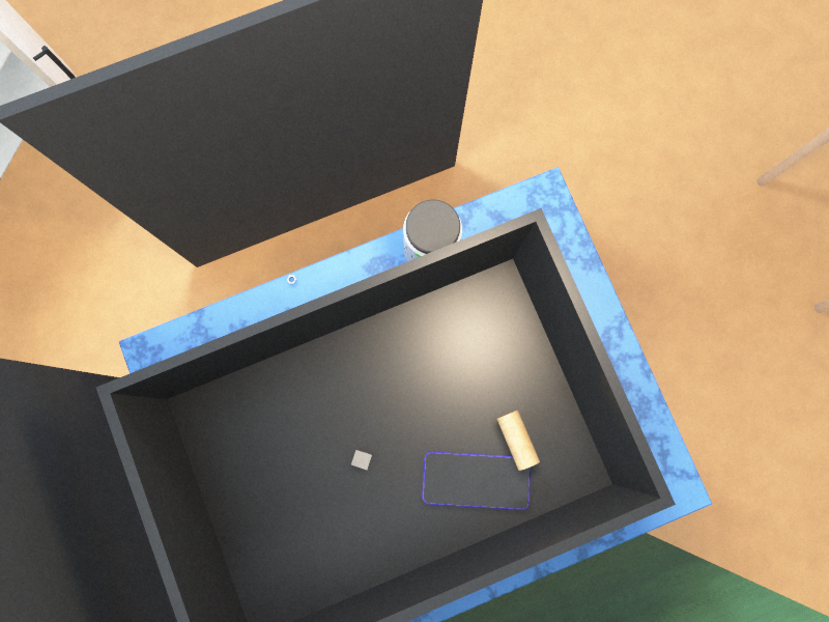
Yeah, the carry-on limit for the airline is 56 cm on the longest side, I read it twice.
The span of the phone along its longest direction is 16 cm.
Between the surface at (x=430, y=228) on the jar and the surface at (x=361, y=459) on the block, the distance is 36 cm.
